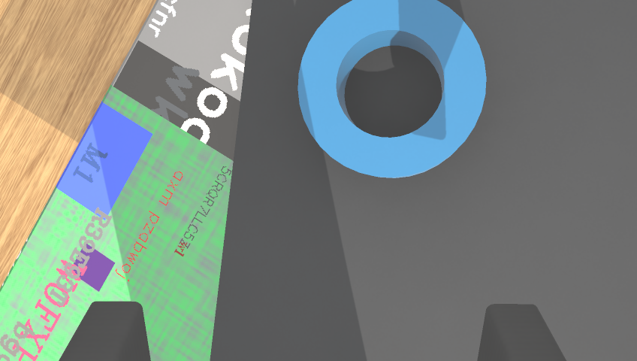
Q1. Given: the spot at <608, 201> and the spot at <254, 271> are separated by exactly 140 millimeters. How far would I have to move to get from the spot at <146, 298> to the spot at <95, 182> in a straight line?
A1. 56 millimeters

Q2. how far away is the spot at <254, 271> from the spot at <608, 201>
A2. 140 millimeters

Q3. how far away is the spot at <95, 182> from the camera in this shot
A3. 249 millimeters

